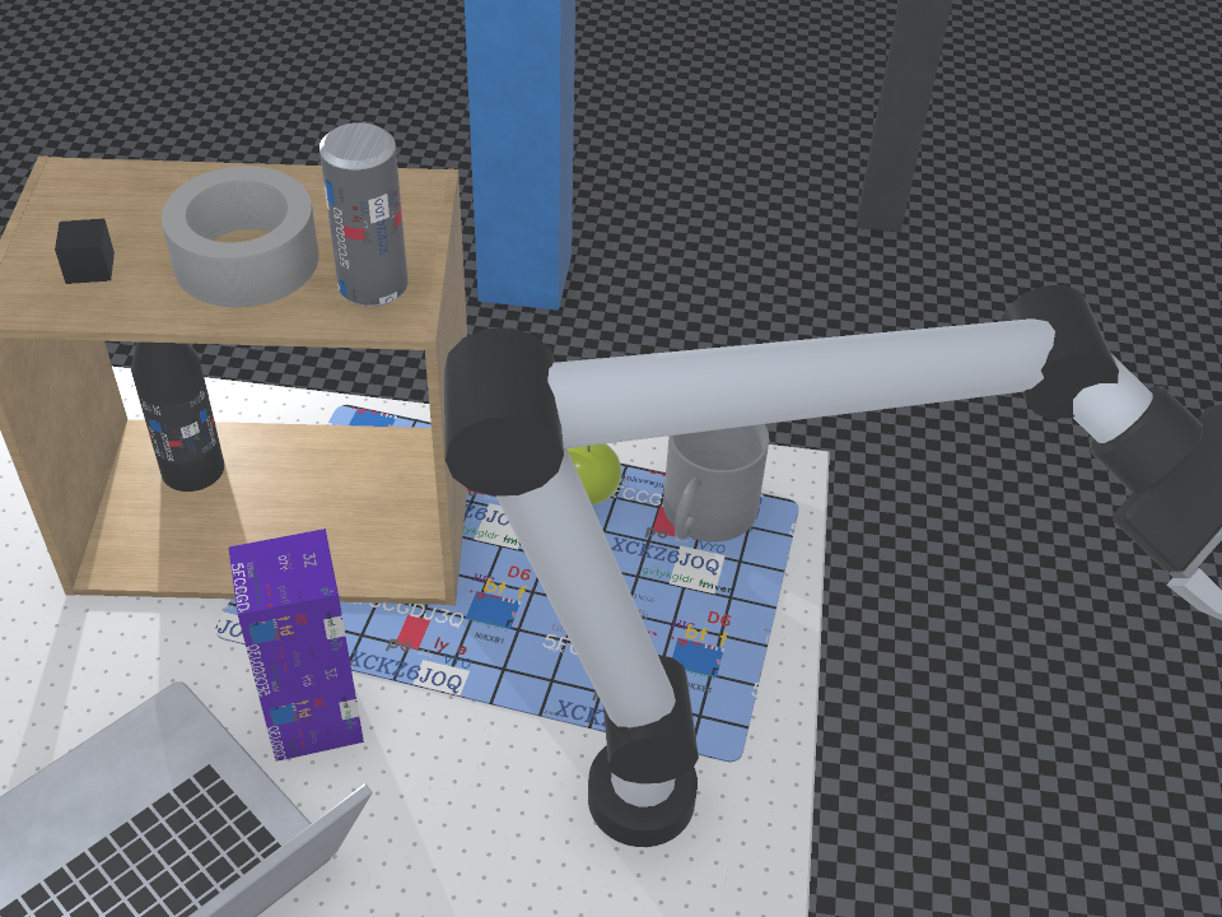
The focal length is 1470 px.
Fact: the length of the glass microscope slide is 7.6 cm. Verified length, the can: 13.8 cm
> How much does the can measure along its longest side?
It's 13.8 cm long.
